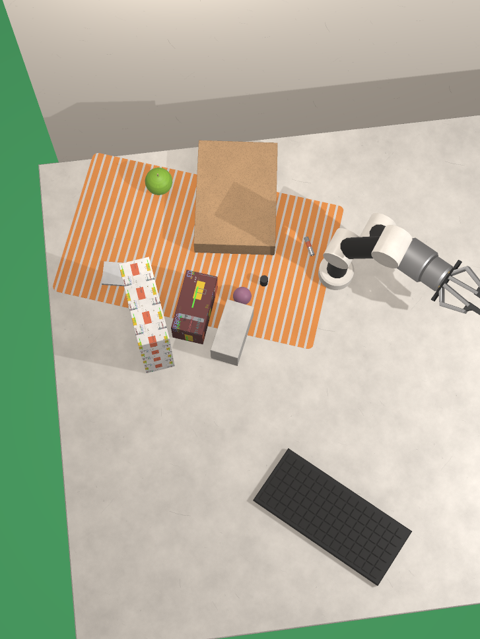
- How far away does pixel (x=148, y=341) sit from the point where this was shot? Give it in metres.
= 2.07
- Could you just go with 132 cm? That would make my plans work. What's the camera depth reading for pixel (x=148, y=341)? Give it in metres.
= 2.07
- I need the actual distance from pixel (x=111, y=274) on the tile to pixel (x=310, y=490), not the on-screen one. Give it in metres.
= 0.63
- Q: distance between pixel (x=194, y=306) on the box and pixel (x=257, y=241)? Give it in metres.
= 0.2
